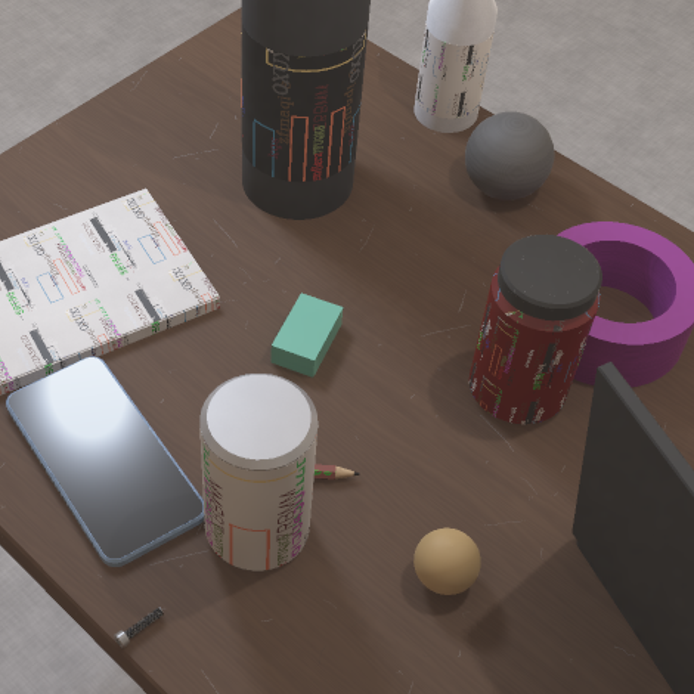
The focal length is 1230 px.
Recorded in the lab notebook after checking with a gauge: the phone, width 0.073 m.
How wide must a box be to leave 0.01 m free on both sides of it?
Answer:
0.093 m
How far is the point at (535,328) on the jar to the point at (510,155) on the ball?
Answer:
approximately 0.21 m
